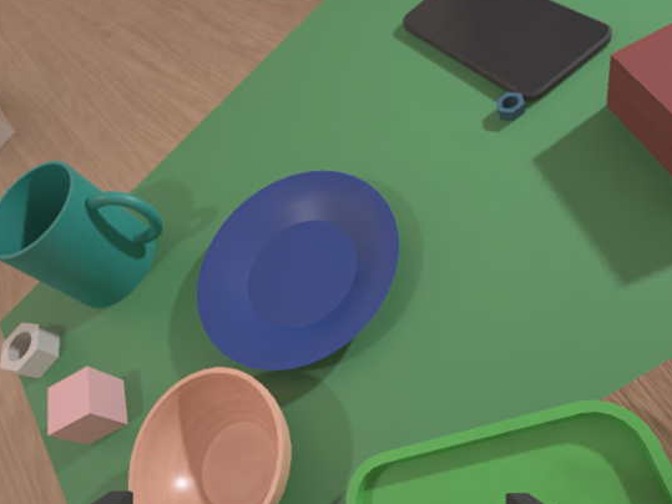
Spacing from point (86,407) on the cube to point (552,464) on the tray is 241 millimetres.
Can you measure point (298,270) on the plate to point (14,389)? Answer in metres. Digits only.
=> 1.174
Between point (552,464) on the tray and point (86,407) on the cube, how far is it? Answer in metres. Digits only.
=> 0.241
